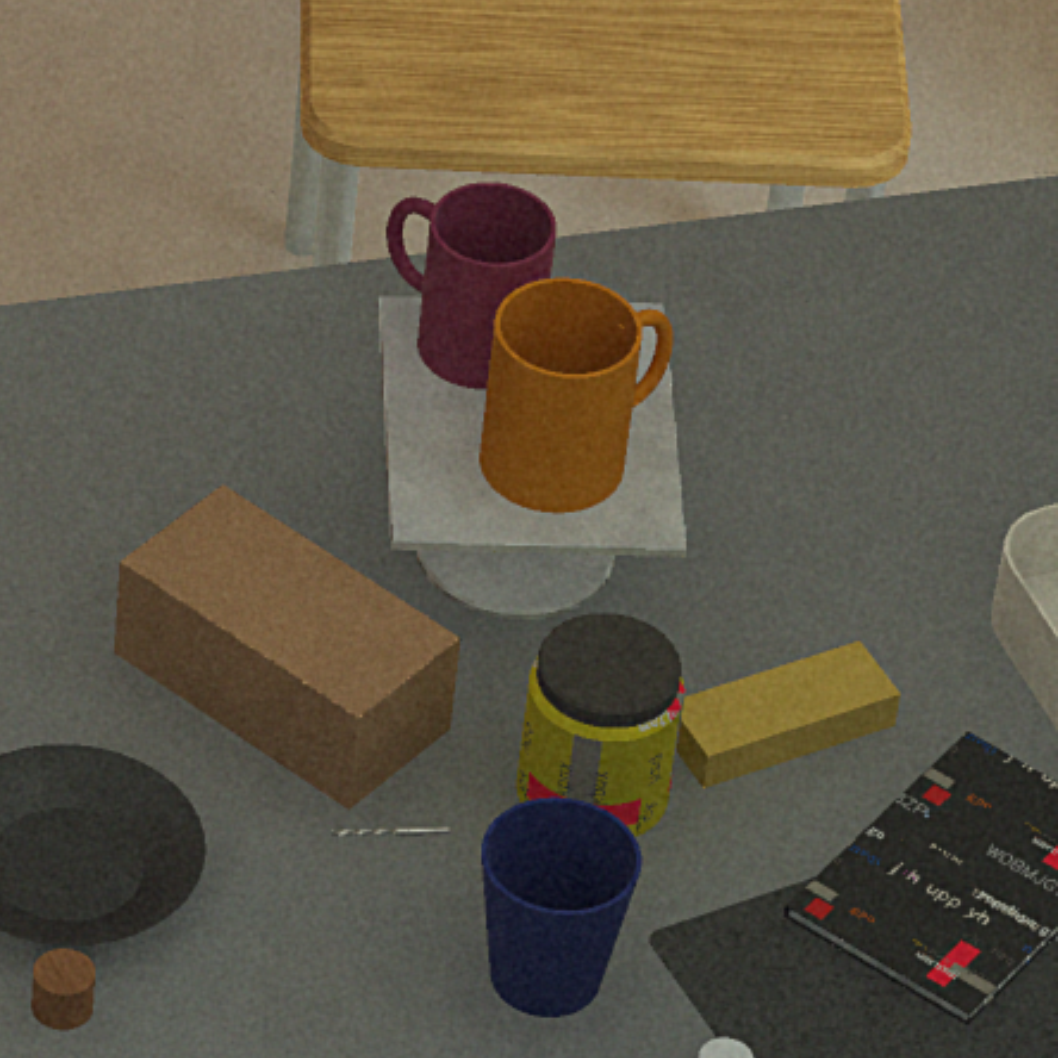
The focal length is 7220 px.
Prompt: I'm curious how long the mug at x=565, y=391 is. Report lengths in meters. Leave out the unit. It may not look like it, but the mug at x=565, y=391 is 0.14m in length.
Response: 0.14

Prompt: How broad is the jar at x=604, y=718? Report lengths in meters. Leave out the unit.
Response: 0.09

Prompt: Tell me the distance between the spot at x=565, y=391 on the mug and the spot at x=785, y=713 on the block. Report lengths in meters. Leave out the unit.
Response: 0.25

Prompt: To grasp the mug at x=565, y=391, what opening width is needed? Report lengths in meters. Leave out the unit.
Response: 0.09

